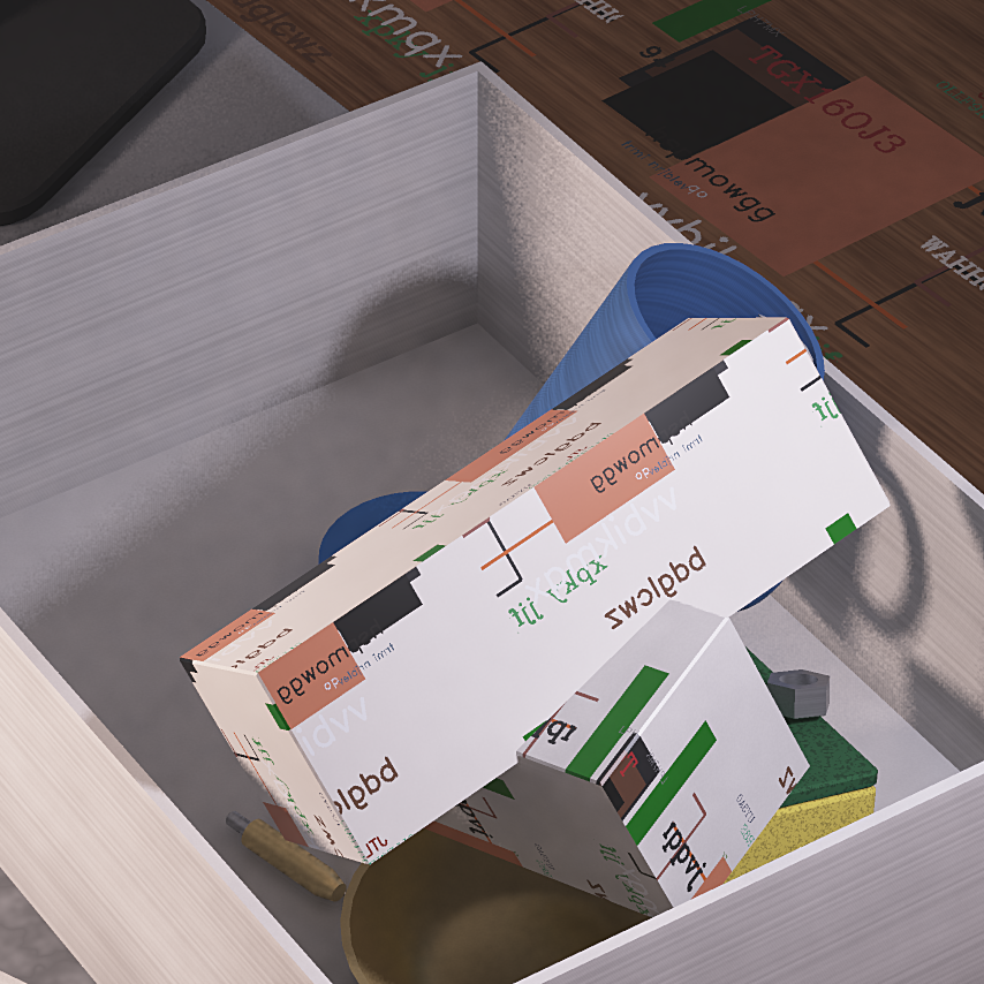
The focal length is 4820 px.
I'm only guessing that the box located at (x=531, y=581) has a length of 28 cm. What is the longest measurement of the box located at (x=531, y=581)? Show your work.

Distance ≈ 149.4 cm
Opposite edges: (249, 777), (827, 392)
Size in the image = sqrt((827 - 249)^2 + (777 - 392)^2) = 694 px
Actual size = distance * size in the image / focal length = 149.4 * 694 / 4820 = 21.5 cm
